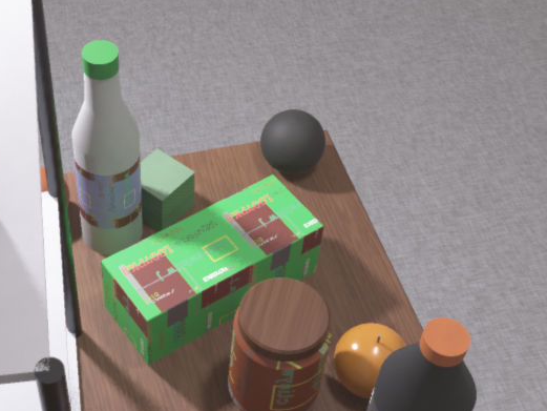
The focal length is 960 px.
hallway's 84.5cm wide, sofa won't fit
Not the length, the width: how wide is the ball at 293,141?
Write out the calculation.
Depth ≈ 96.8 cm
Endpoints: (260, 141), (324, 141)
Size in pixels = 324 - 260 = 64 px
Real size = depth * size in pixels / focal length = 96.8 * 64 / 960 = 6.5 cm
